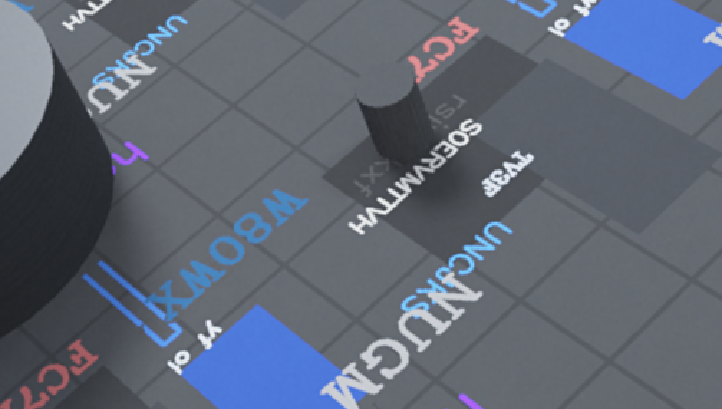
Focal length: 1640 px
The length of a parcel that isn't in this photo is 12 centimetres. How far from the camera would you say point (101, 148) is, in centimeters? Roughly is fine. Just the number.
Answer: 51
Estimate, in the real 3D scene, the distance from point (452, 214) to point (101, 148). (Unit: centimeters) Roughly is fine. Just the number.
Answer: 12
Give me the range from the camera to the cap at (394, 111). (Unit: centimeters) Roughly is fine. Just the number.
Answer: 47
